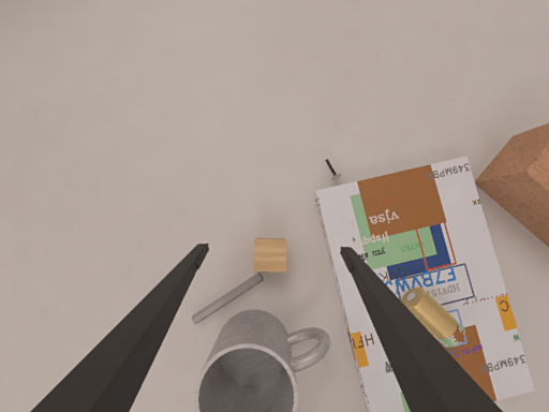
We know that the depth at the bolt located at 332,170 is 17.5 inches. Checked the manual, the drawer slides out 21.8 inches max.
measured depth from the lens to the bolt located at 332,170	17.5 inches
